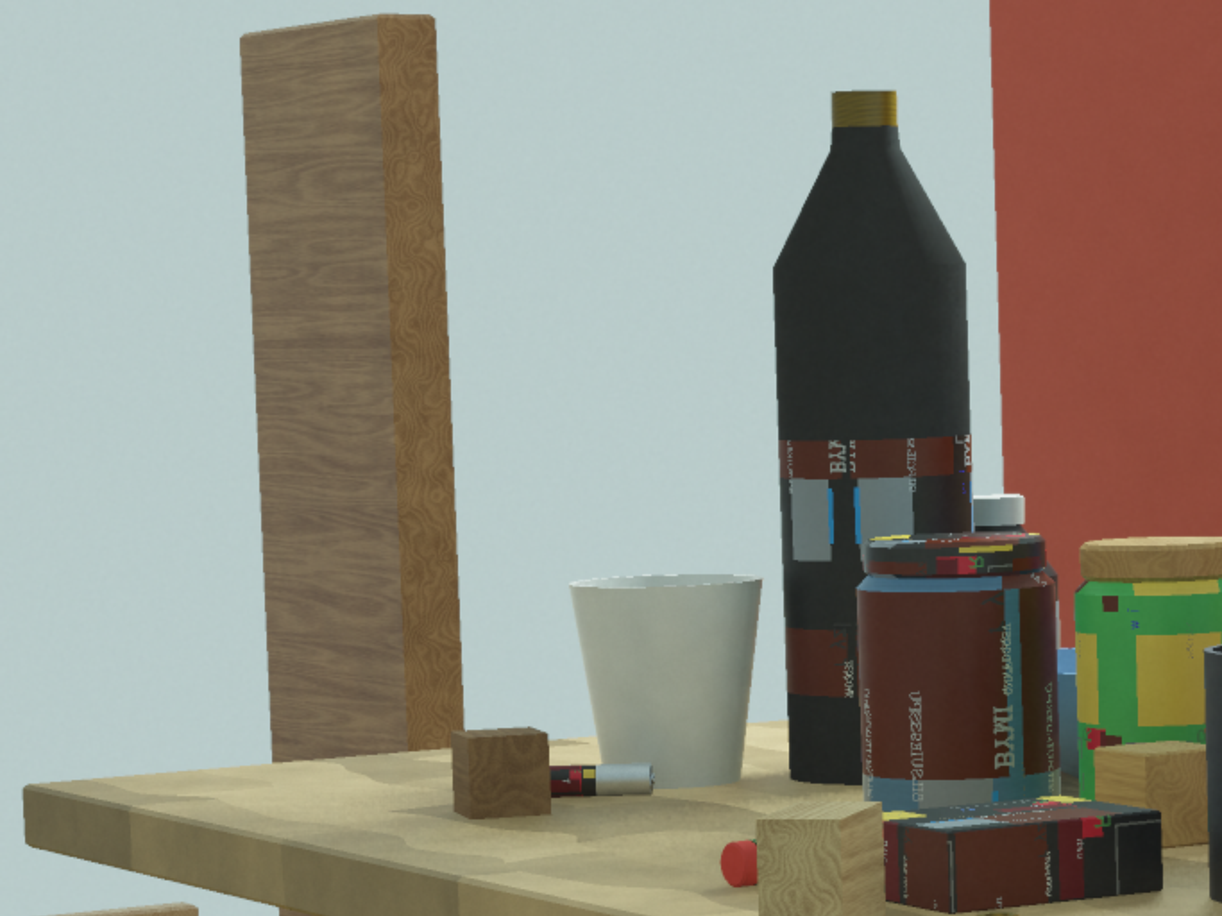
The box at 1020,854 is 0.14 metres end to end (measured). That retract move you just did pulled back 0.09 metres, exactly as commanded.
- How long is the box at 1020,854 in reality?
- The true length of the box at 1020,854, not its pixel size, is 0.14 metres.
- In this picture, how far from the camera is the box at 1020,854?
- Along the camera's viewing axis, the box at 1020,854 is 2.35 metres out.
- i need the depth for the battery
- The camera sees the battery at a depth of 2.9 metres.
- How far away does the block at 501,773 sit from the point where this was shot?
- The z-distance from the camera to the block at 501,773 is 2.81 metres.
